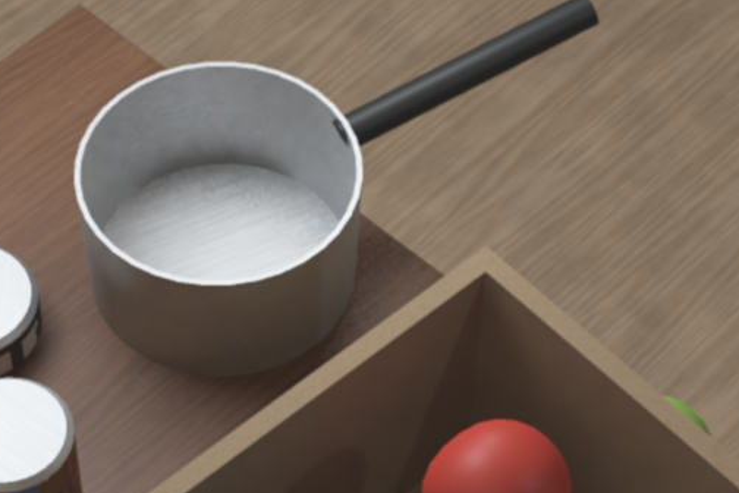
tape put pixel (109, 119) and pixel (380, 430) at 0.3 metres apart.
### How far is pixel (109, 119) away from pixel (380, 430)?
0.3 metres

